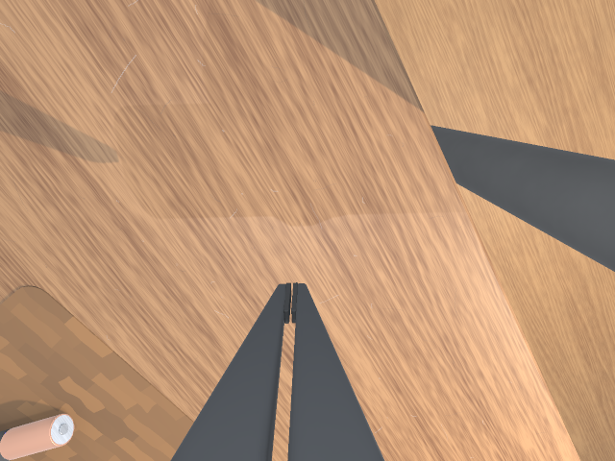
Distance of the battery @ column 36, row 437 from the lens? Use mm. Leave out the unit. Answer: 250
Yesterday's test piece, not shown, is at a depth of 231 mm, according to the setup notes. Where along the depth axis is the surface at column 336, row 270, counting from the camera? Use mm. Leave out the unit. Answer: 227
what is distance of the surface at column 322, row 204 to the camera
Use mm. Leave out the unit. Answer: 212
